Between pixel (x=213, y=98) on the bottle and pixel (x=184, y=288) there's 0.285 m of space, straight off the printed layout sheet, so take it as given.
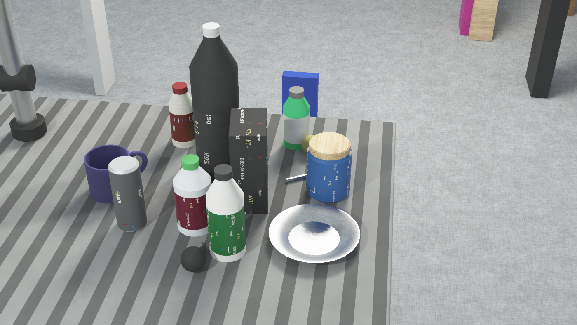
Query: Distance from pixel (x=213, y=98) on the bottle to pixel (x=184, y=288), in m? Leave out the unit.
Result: 0.285
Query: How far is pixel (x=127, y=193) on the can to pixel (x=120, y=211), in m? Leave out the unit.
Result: 0.037
